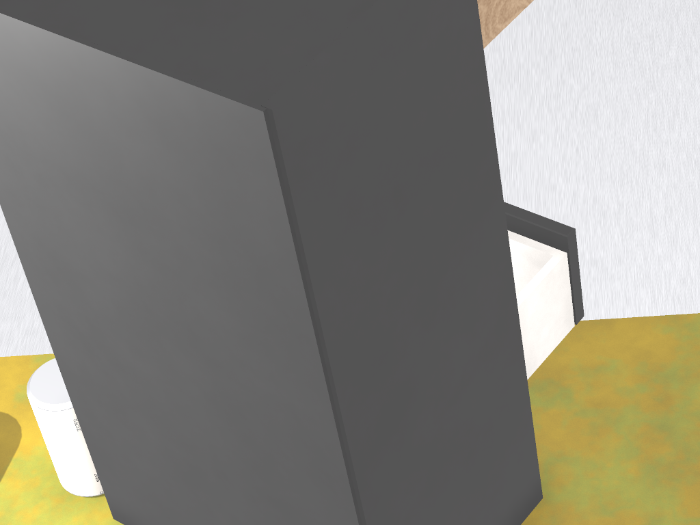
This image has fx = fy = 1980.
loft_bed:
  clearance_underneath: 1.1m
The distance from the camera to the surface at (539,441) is 1.75m.
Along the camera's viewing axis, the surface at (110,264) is 1.46m out.
